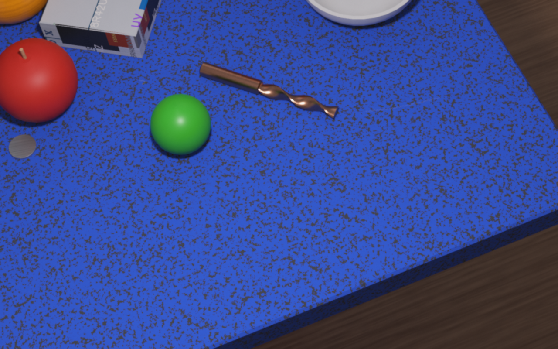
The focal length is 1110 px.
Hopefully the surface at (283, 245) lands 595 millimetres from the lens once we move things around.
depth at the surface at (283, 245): 757 millimetres.
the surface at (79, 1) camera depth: 834 millimetres.
